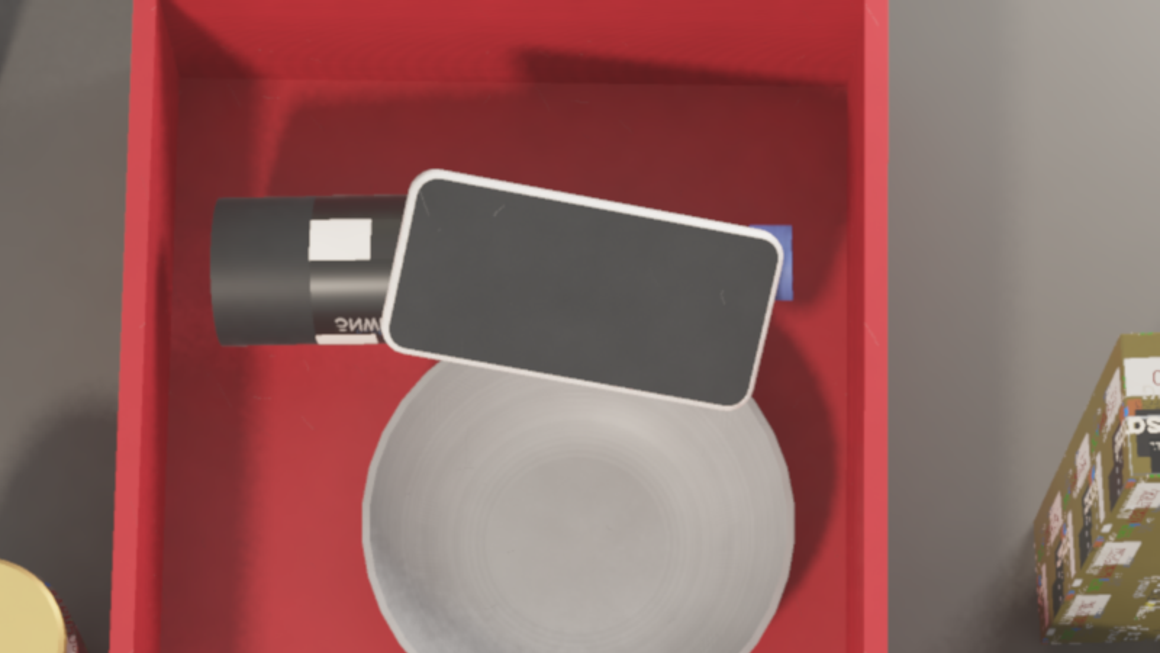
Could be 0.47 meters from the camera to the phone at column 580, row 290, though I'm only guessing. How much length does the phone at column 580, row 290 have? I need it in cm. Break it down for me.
Depth ~ 184.8 cm
Opposite edges: (396, 256), (767, 326)
Size in pixels = sqrt((767 - 396)**2 + (326 - 256)**2) = 378 px
Focal length ~ 4690 px
Actual size = depth * size in pixels / focal length = 184.8 * 378 / 4690 = 14.9 cm
